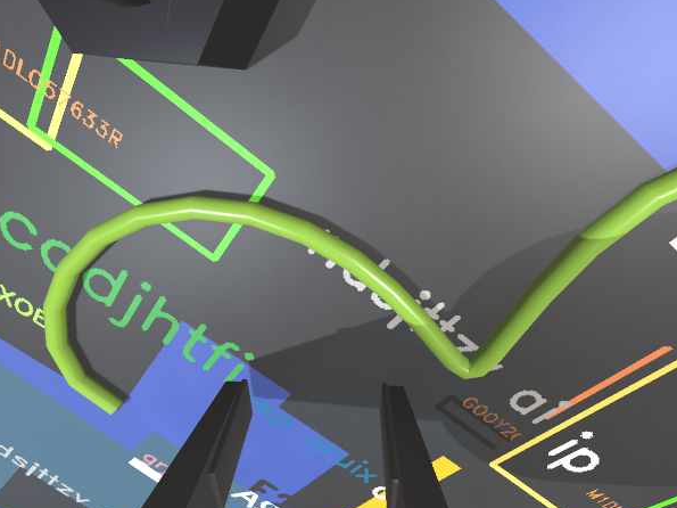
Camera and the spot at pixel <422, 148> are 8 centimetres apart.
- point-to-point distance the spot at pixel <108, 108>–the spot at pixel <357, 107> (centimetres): 6
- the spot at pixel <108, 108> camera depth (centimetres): 9
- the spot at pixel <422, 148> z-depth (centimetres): 8
